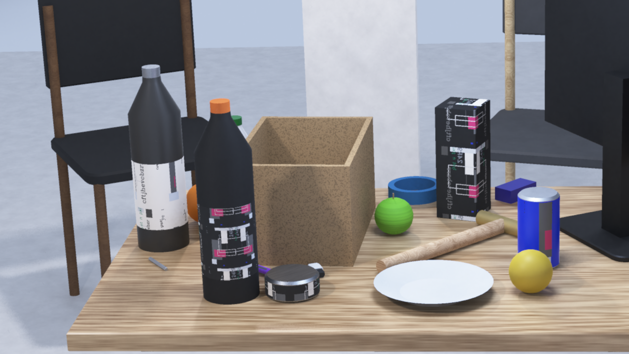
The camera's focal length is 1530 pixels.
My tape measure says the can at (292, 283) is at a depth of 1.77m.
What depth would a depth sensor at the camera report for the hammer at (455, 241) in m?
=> 1.91m
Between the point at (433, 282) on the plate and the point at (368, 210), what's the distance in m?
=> 0.24m
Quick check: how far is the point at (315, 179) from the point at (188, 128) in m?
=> 1.35m
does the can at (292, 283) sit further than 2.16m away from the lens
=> no
